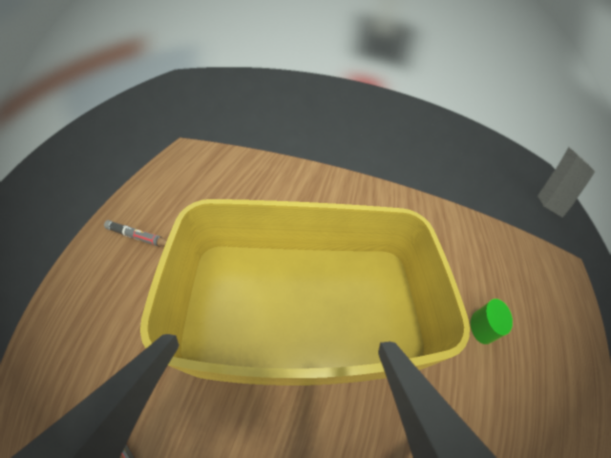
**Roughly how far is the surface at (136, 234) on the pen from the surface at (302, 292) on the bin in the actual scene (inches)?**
6.9 in

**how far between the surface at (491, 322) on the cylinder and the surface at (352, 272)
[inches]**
5.4 in

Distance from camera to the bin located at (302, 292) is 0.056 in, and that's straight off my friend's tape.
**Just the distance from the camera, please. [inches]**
That 0.056 in doesn't fit this picture. I'd estimate 7.4 in.

